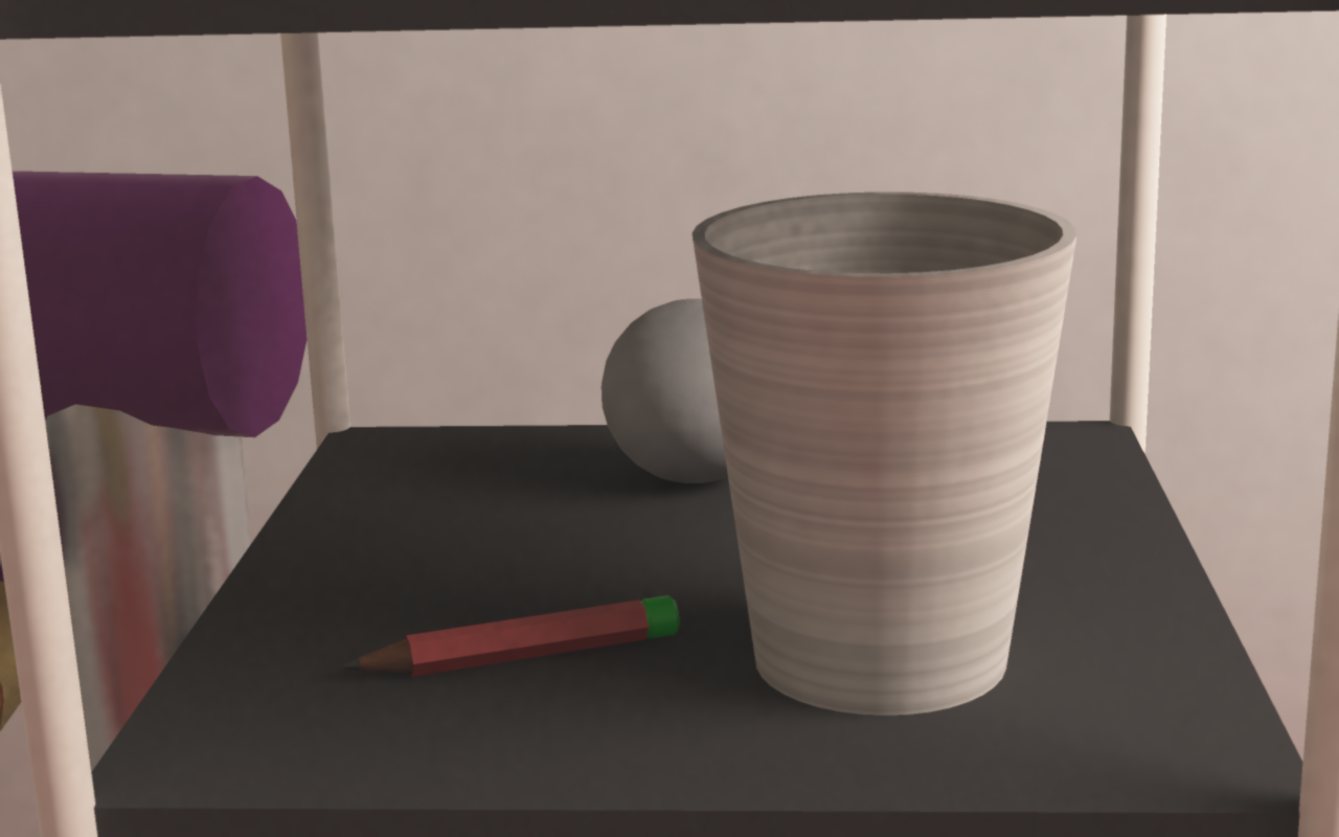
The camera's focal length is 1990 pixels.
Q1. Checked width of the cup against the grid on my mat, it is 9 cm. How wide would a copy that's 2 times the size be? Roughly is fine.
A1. That comes to 18 cm.

